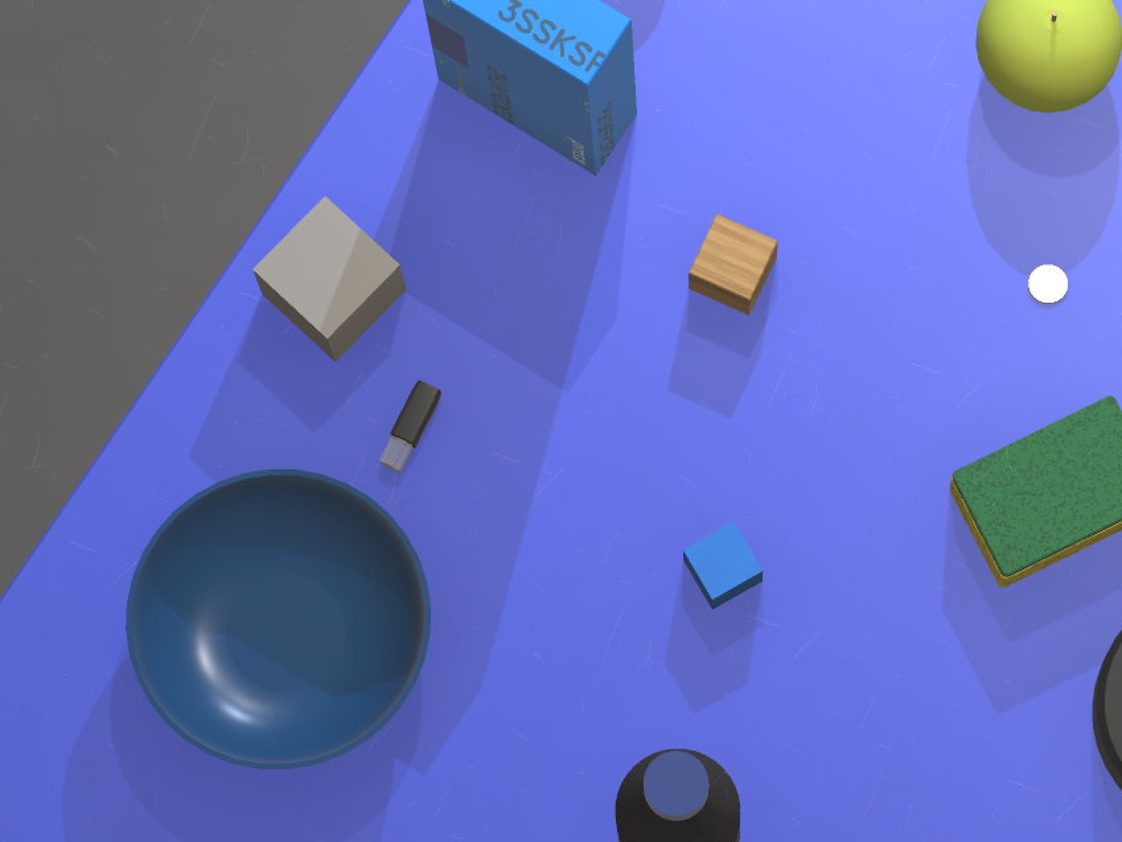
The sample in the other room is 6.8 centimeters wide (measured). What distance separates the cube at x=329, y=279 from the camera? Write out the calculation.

Real size: about 6.5 cm
Endpoints: (284, 236), (374, 320)
Apparent size = sqrt((374 - 284)^2 + (320 - 236)^2) = 123 px
Focal length: about 4920 px
Depth = focal length * real size / apparent size = 4920 * 6.5 / 123 = 260.0 cm
